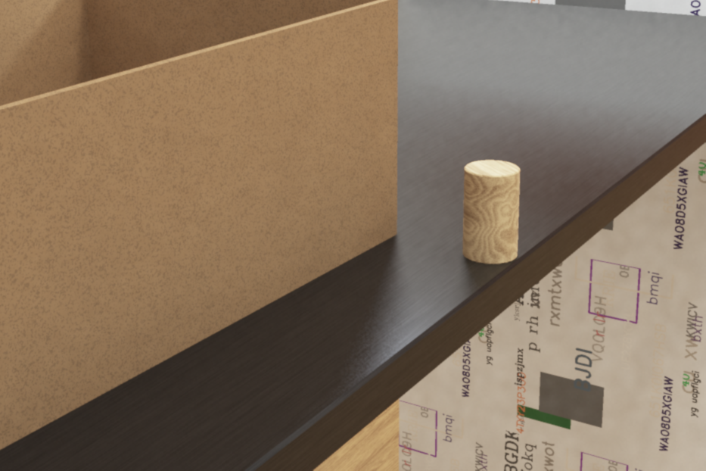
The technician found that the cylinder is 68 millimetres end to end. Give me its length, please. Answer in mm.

68

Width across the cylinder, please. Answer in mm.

35

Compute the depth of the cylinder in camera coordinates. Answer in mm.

823

